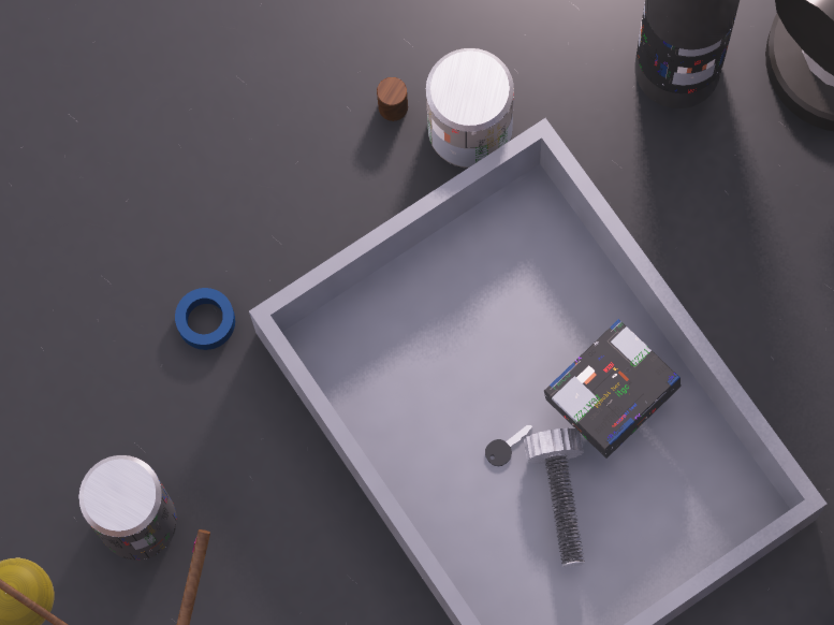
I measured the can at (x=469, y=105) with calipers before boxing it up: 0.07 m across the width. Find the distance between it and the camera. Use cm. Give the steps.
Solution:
Real size ≈ 7.0 cm (from the question)
Edges: (427, 108), (512, 108)
Apparent size = 512 - 427 = 85 px
Focal length ≈ 2680 px
Depth = focal length × real size / apparent size = 2680 × 7.0 / 85 = 220.7 cm
